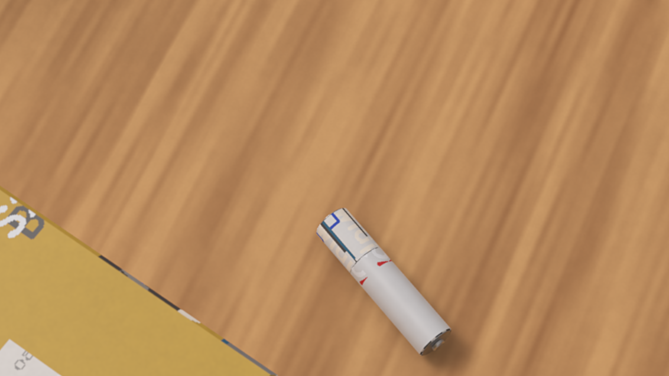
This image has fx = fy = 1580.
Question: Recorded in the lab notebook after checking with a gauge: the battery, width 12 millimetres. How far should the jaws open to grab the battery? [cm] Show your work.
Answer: Actual span = 1.2 cm (your figure)
Answer: 1.2 cm
